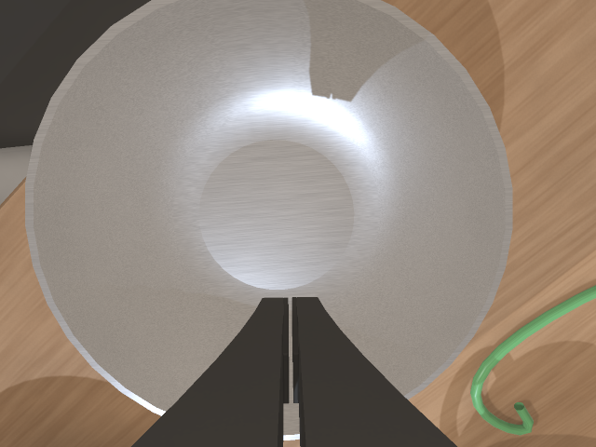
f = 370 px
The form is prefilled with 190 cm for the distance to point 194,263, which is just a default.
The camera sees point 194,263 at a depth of 19.3 cm.
